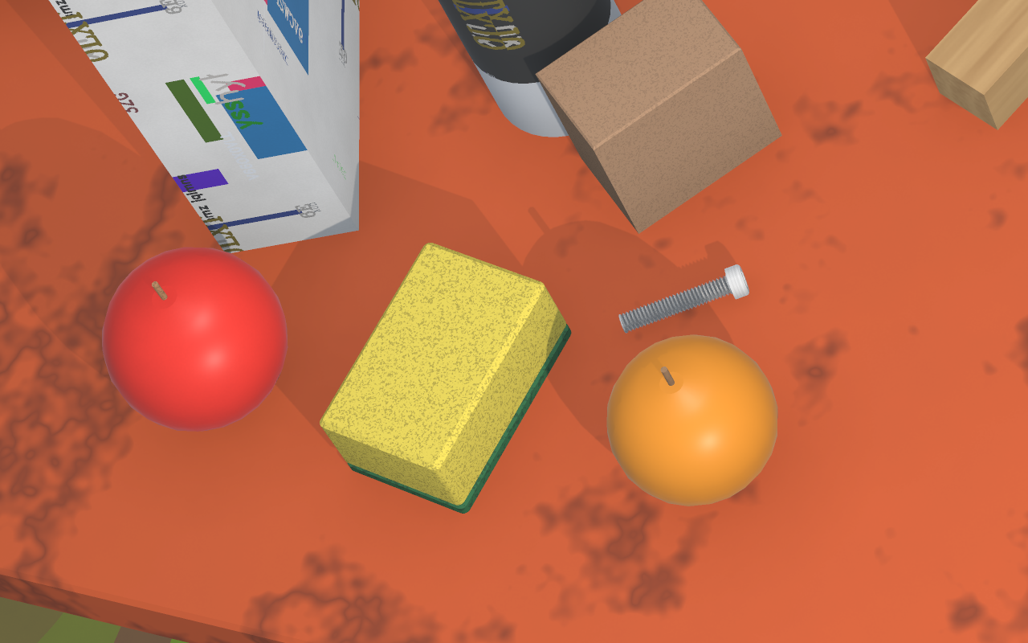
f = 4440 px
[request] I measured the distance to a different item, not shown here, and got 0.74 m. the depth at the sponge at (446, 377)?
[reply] ~1.67 m
